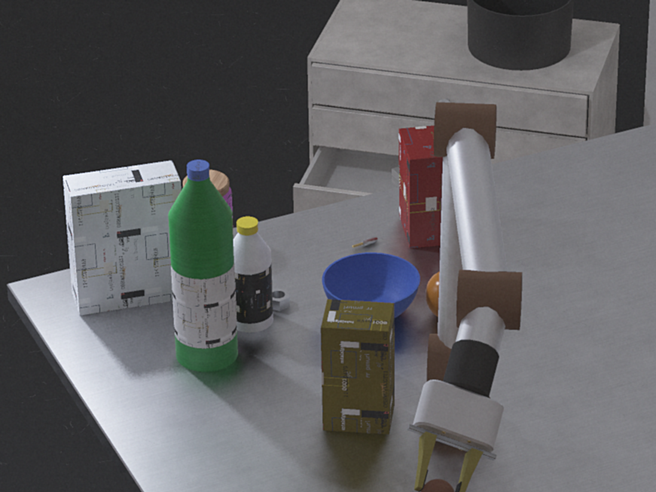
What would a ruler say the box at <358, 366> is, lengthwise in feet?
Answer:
0.6
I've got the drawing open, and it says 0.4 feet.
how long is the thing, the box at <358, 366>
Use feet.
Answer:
0.4
